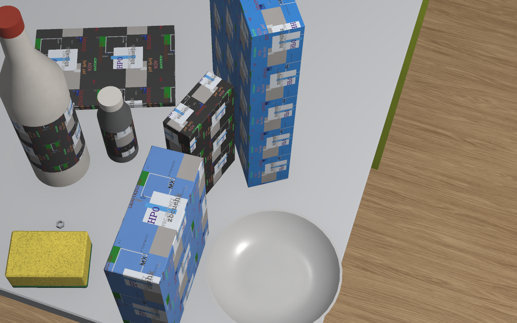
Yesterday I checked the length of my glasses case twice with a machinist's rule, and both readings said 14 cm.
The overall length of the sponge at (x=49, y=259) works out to 9.8 cm.
